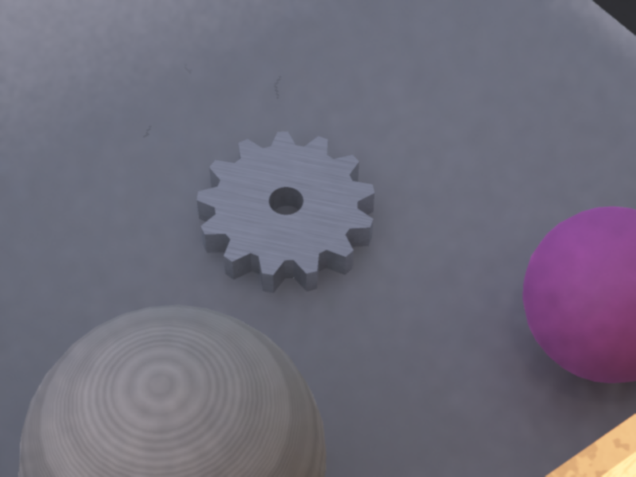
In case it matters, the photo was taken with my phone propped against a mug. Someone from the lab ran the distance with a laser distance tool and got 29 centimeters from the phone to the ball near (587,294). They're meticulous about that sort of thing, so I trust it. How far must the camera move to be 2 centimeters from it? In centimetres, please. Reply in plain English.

That would be 27 centimeters.

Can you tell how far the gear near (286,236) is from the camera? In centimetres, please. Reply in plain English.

The camera sees the gear near (286,236) at a depth of 33 centimeters.

